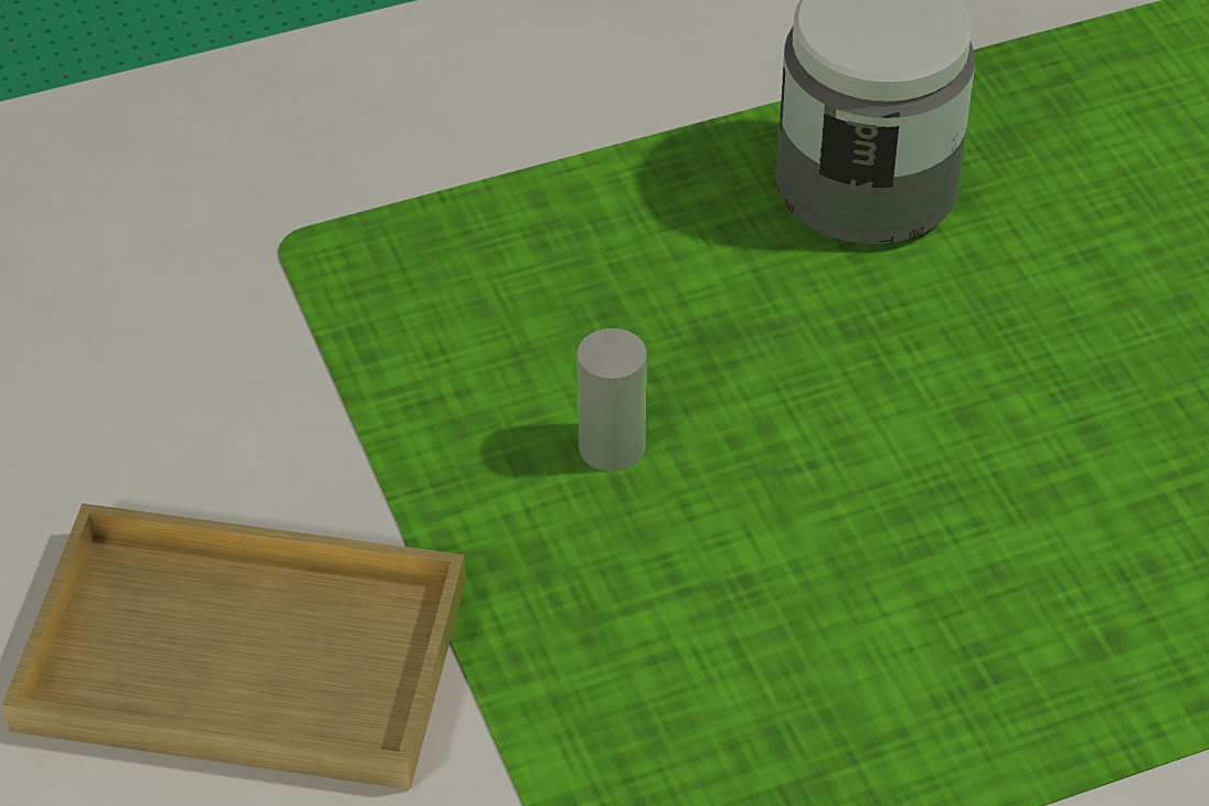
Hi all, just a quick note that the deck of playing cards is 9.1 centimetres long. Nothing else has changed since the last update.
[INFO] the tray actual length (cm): 16.7
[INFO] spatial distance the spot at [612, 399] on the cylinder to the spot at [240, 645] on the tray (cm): 18.5
